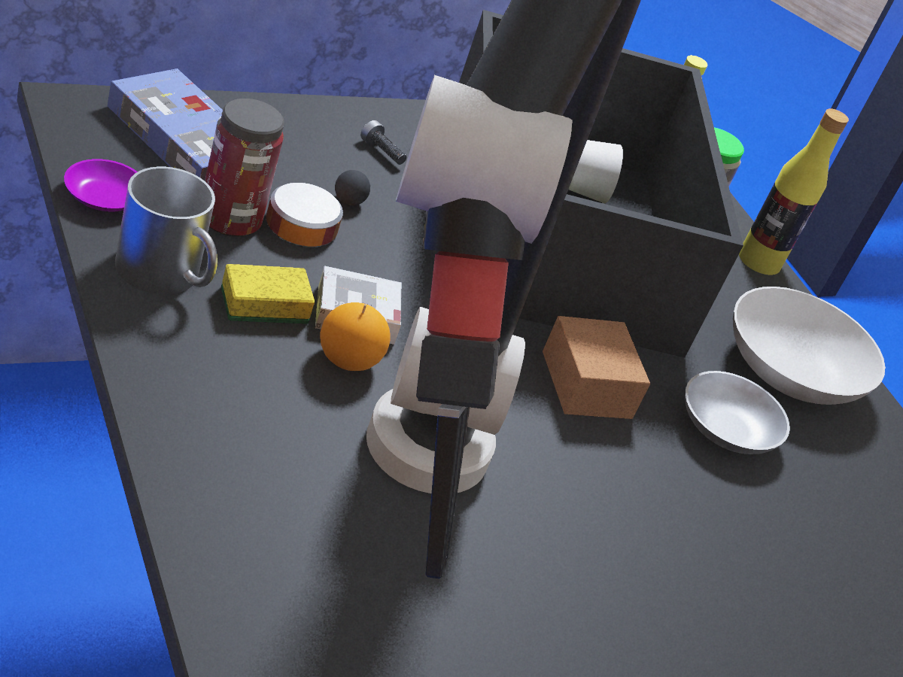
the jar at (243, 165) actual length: 15 centimetres
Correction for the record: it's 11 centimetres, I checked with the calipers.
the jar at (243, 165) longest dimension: 11 centimetres
